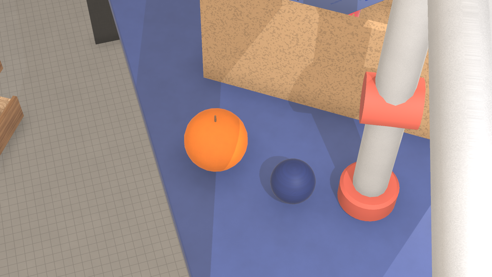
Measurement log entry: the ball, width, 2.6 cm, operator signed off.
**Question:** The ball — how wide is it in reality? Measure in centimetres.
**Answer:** 2.6 cm

